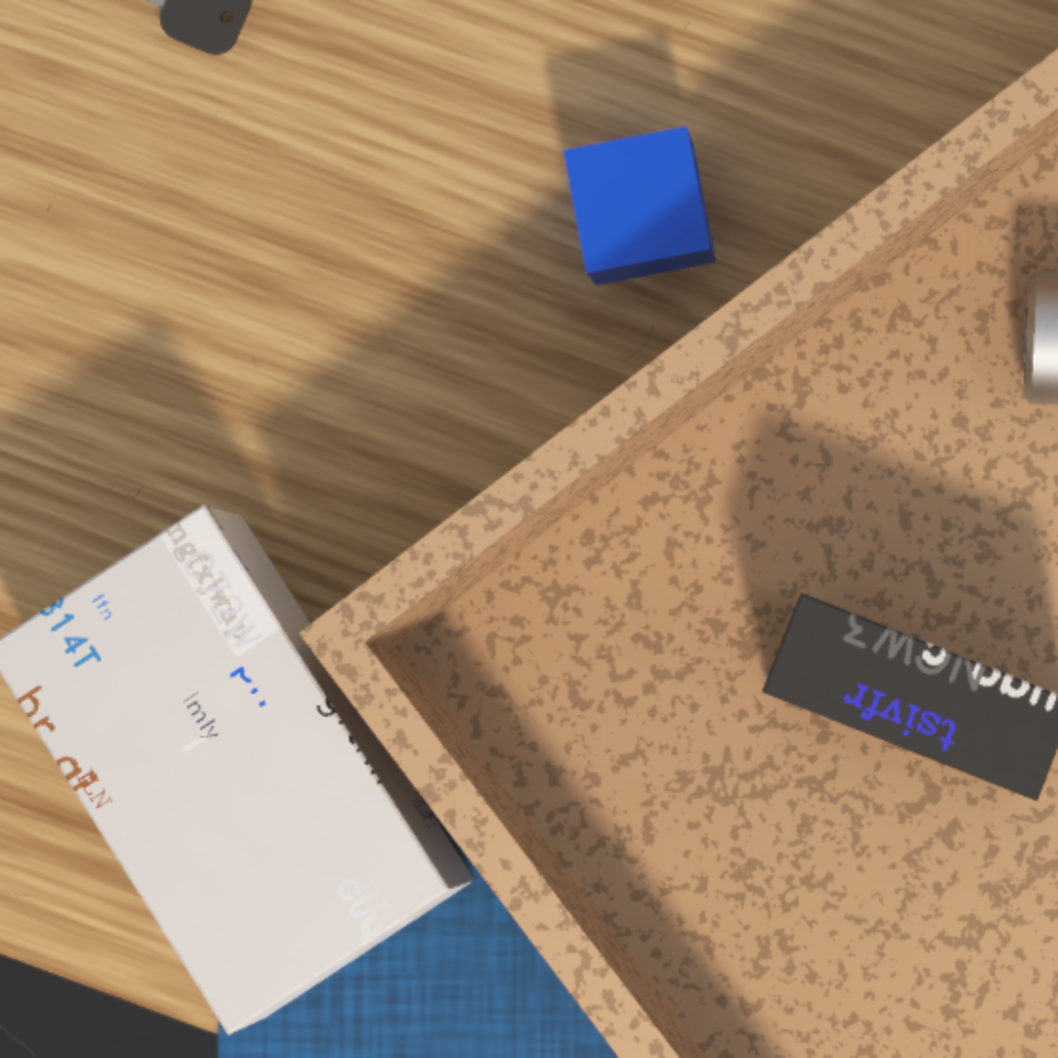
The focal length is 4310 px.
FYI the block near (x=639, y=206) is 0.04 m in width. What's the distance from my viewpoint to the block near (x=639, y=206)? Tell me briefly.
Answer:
It's 1.33 m away.
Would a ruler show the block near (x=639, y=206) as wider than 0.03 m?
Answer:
Yes.
